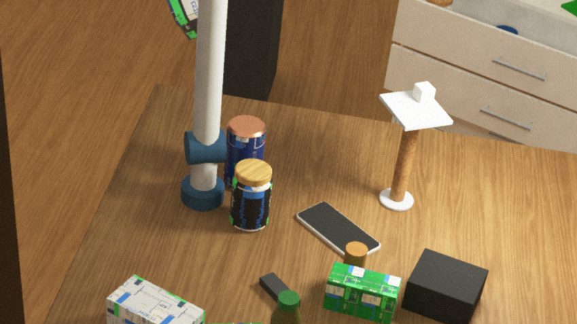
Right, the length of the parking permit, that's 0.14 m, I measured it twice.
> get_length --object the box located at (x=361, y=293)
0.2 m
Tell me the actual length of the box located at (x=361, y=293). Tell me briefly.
The longest visible dimension of the box located at (x=361, y=293) is 0.2 m.
